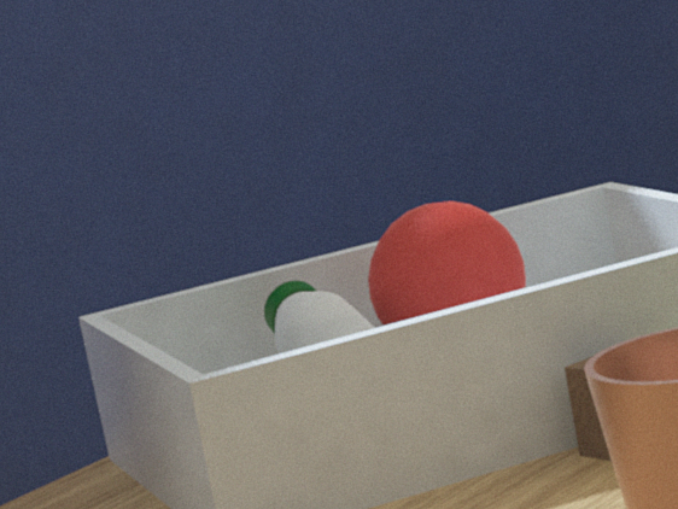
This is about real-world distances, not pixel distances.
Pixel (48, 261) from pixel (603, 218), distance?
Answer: ~34.8 cm
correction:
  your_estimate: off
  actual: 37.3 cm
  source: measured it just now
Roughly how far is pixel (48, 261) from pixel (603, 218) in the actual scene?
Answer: 37.3 cm
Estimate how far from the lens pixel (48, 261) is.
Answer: ~148.1 cm
